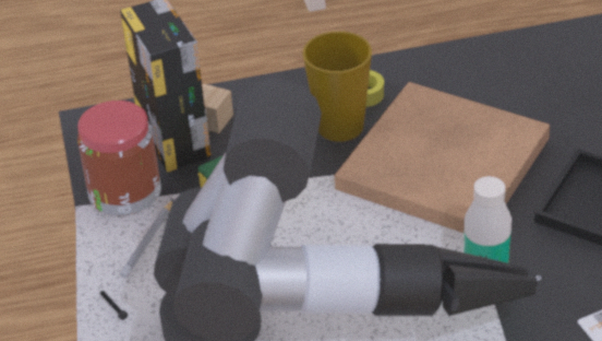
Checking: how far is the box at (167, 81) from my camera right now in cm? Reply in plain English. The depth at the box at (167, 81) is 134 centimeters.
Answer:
The stated value is 134 centimeters.
